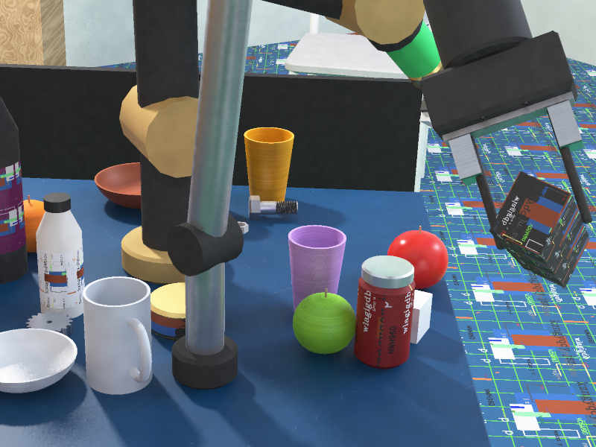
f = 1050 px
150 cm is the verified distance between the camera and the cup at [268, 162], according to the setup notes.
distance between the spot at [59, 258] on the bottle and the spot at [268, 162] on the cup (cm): 41.7
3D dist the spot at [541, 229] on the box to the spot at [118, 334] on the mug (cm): 49.2
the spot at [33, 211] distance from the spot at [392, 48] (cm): 49.3
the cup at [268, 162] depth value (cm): 150
